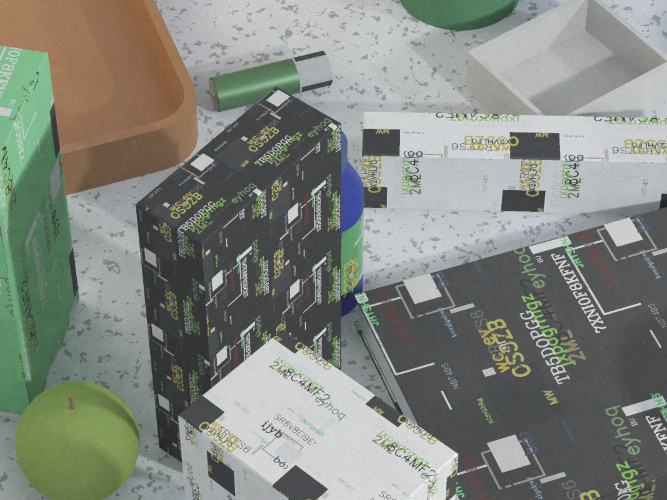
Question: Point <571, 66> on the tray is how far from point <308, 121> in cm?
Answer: about 32.9 cm

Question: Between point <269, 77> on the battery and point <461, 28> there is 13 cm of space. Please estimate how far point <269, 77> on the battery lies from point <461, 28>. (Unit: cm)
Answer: 13 cm

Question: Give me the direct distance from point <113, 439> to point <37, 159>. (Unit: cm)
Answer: about 14 cm

